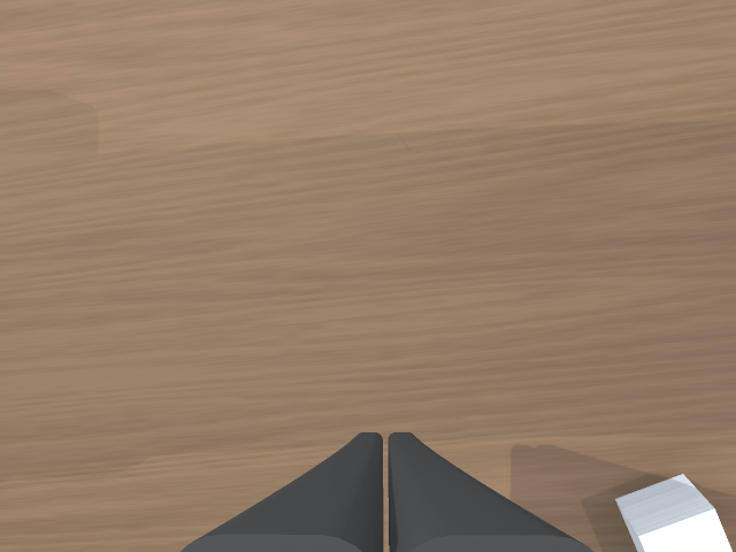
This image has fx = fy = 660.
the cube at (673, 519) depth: 0.194 meters.
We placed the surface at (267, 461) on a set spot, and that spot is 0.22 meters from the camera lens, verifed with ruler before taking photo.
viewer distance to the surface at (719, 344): 0.203 meters.
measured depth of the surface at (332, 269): 0.209 meters.
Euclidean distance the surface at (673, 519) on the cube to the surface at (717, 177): 0.102 meters.
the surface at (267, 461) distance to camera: 0.22 meters.
